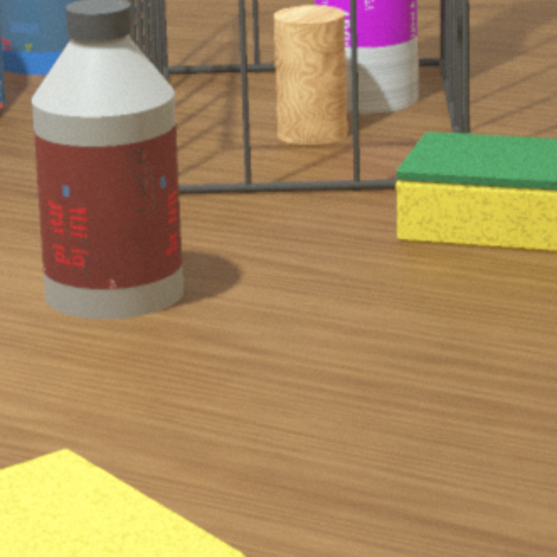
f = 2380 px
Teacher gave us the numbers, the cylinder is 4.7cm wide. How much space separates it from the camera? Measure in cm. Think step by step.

Physical span ≈ 4.7 cm (your figure)
Endpoints: (277, 76), (346, 73)
Span in the image = √((346 - 277)² + (76 - 73)²) = 69 px
Depth = focal length · physical span / span in the image = 2380 · 4.7 / 69 = 162.1 cm
